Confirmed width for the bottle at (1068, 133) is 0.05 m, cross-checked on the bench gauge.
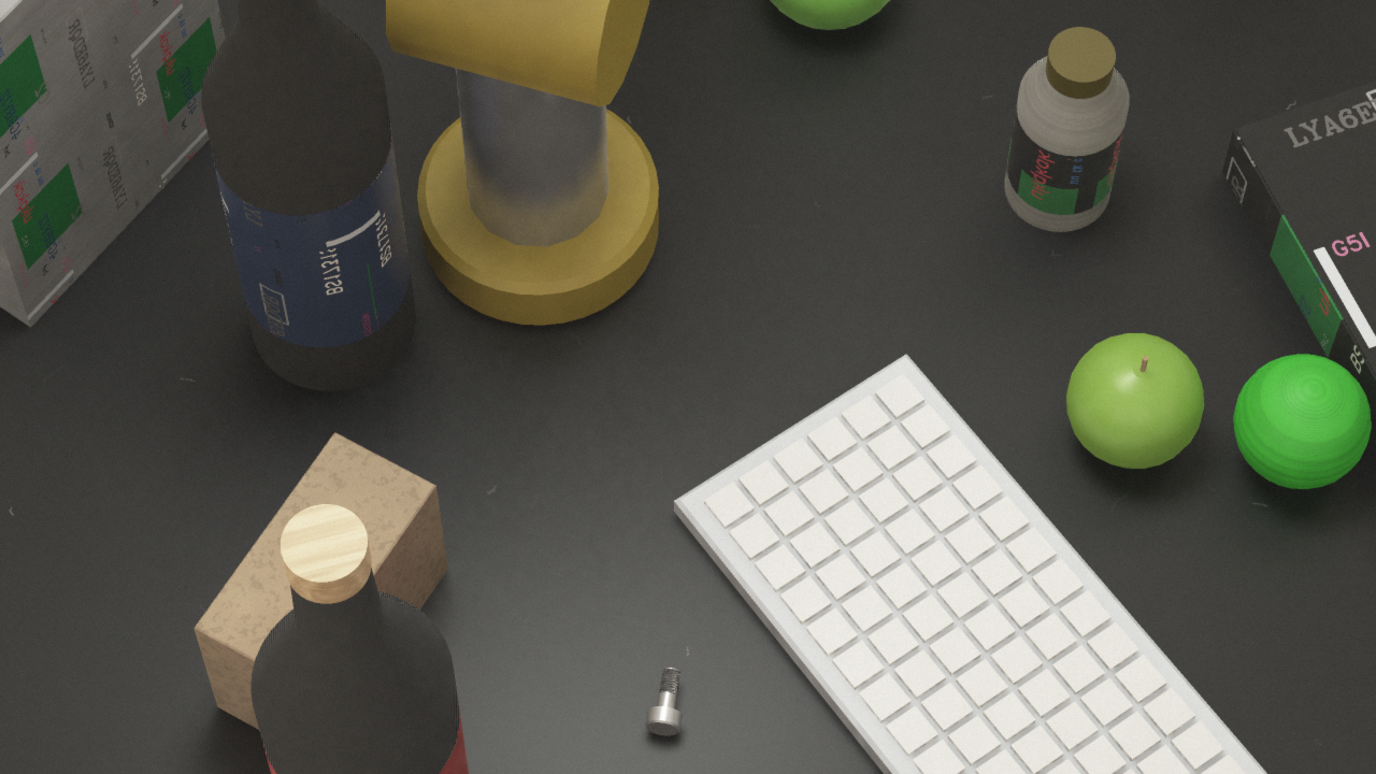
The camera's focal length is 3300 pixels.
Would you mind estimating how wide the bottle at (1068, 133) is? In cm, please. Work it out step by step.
Actual size = 5.0 cm, as given
So the width is 5.0 cm.
